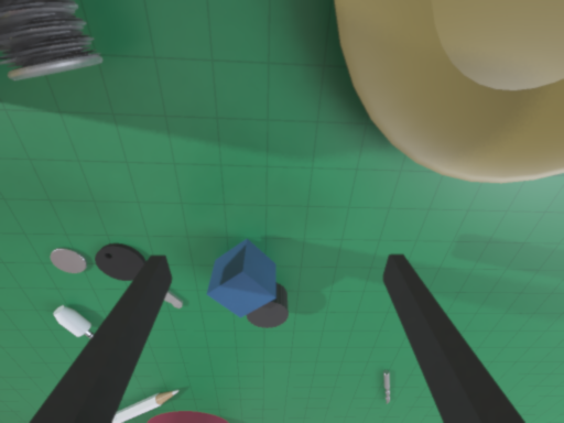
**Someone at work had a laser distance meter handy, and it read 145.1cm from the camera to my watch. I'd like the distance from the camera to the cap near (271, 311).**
~16cm

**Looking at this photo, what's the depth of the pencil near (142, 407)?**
~23.9cm

